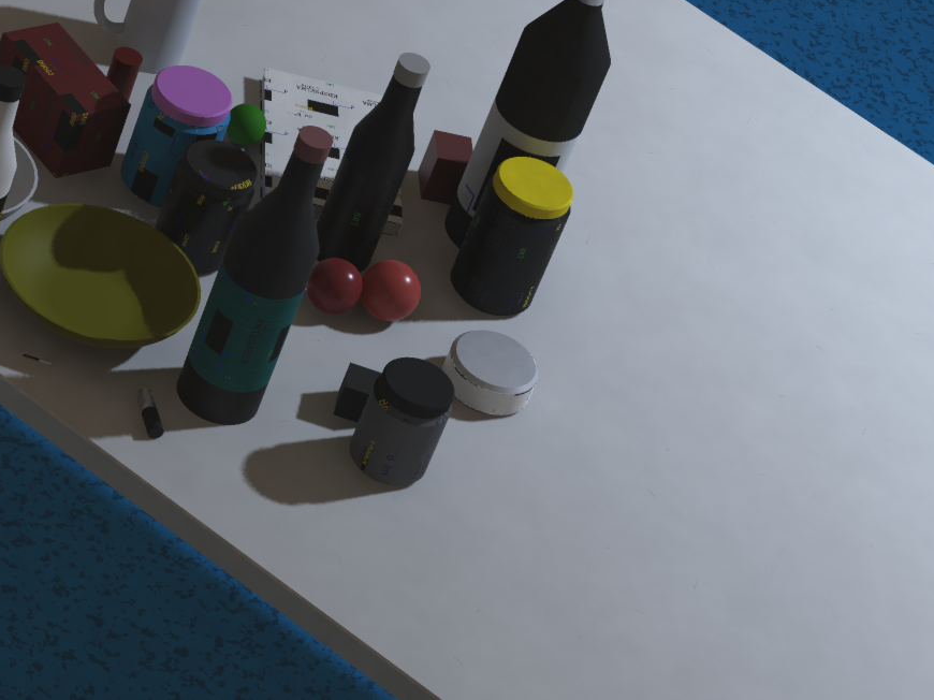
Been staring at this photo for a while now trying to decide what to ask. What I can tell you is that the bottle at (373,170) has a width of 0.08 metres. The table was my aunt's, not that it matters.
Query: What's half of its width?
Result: That comes to 0.04 metres.
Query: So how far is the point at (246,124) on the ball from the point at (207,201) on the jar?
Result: The point at (246,124) on the ball and the point at (207,201) on the jar are 0.3 metres apart.
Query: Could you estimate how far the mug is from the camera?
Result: The depth of the mug is 5.05 metres.
